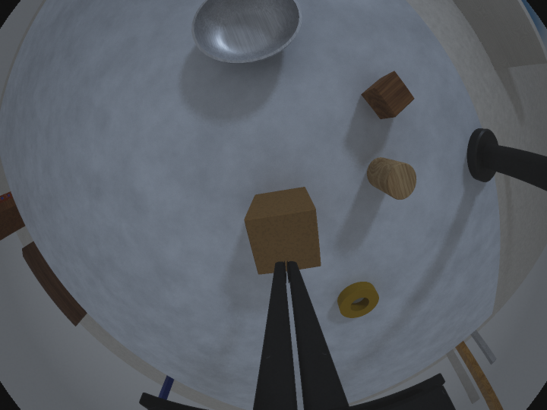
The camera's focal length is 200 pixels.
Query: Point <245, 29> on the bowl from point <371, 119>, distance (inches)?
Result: 7.3
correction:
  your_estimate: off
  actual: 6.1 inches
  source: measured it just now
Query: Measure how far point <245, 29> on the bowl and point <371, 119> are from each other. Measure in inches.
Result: 6.1
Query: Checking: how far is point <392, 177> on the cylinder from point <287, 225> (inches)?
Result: 3.8
